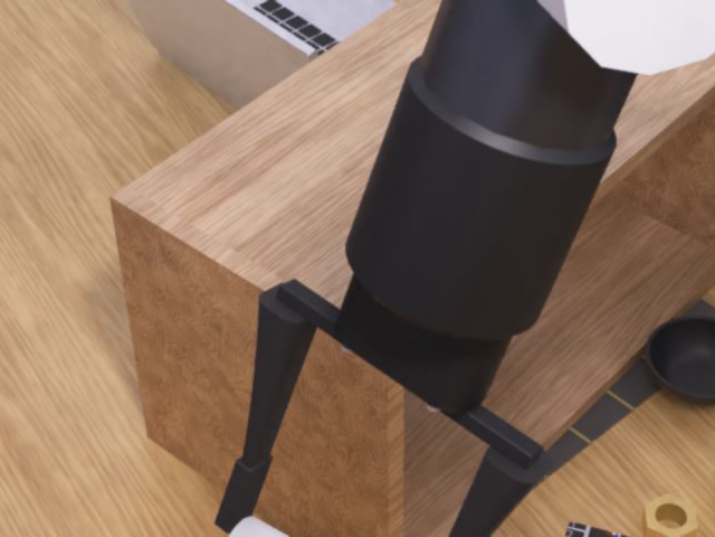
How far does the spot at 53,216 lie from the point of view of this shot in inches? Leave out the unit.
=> 50.2
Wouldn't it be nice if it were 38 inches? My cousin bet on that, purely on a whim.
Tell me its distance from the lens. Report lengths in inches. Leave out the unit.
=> 50.2
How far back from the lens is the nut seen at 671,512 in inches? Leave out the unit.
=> 40.8
